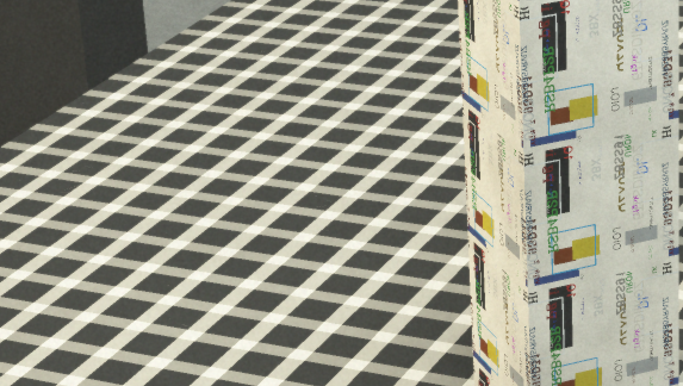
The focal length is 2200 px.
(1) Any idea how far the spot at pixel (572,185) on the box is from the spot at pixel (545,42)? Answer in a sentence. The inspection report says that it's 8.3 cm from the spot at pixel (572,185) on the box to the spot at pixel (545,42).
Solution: The distance from the spot at pixel (572,185) on the box to the spot at pixel (545,42) is 8.3 cm.
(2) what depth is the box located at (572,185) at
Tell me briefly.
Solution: The box located at (572,185) sits 115.2 cm from the camera.
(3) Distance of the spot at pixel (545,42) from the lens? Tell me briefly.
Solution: The depth of the spot at pixel (545,42) is 111.5 cm.
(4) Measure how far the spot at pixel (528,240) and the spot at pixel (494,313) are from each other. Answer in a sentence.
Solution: Measured in 3D, the distance from the spot at pixel (528,240) to the spot at pixel (494,313) is 8.1 cm.
